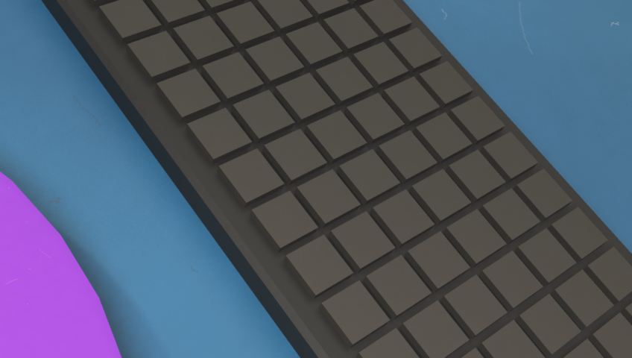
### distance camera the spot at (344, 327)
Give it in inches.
10.8 in.

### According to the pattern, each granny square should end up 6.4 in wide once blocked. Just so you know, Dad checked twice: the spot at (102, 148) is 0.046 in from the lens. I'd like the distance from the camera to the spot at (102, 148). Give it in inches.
That 0.046 in doesn't fit this picture. I'd estimate 12 in.

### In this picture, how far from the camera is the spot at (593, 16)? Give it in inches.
16.7 in.

